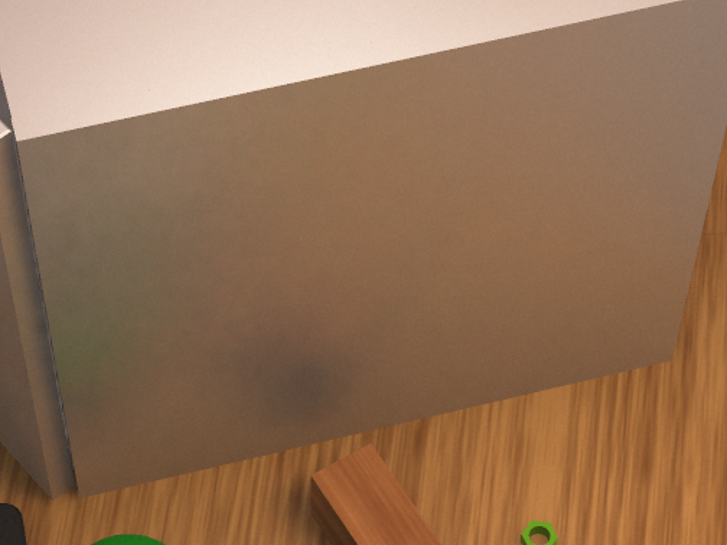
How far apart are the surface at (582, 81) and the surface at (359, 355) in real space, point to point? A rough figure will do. 21cm
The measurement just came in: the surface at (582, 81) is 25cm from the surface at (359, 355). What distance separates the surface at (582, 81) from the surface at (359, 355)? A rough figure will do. 25cm
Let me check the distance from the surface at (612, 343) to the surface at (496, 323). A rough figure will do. 9cm
